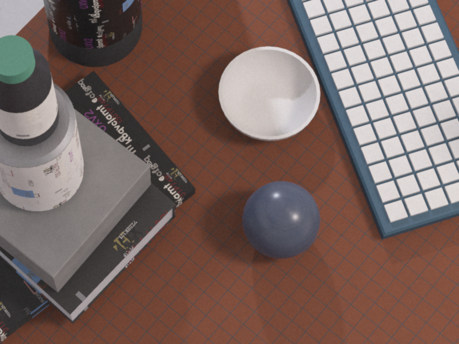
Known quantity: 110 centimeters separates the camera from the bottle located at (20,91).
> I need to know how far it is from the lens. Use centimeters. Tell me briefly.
110 centimeters from the camera.
